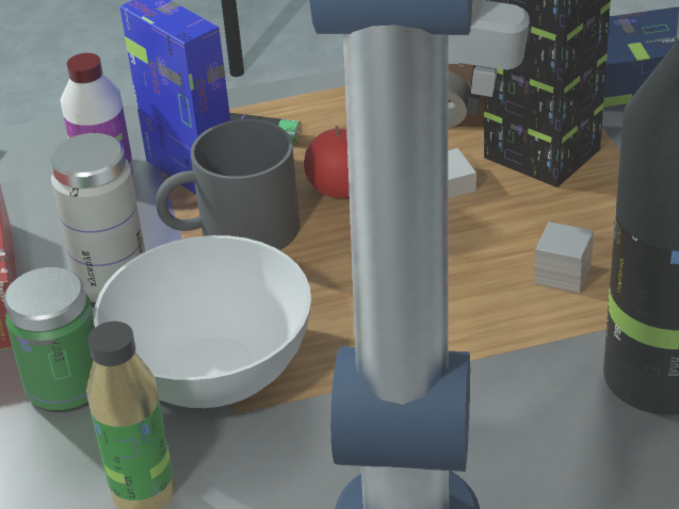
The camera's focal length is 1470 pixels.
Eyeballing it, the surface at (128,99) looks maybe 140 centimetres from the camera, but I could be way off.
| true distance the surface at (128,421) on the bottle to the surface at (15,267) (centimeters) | 32.6 |
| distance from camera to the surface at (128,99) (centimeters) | 278.6 |
